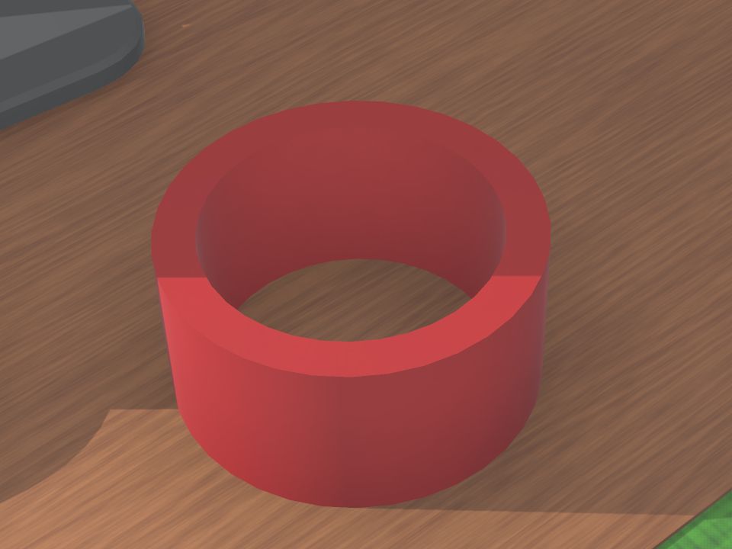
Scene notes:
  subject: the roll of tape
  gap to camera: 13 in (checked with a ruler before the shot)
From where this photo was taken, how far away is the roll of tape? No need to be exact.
The range from the camera to the roll of tape is 13 in.

